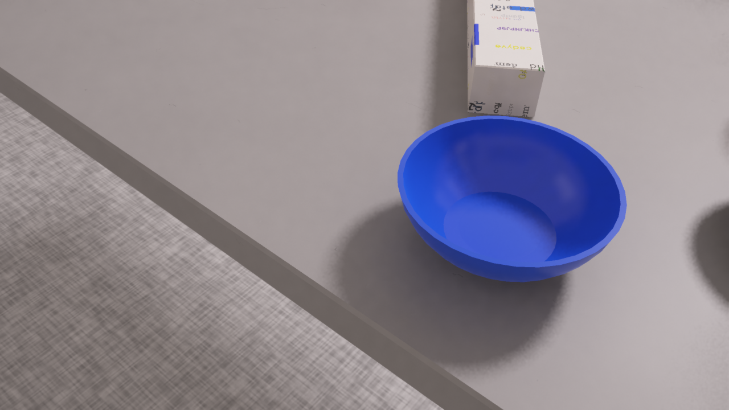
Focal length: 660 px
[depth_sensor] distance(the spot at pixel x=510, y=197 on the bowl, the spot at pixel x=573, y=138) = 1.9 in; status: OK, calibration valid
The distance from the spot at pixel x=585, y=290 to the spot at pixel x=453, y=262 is 3 in.
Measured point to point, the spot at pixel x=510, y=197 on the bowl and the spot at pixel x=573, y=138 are 1.9 in apart.
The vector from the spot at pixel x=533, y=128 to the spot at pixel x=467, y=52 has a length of 5.7 in.
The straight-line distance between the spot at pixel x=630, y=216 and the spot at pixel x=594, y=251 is 3.5 in.
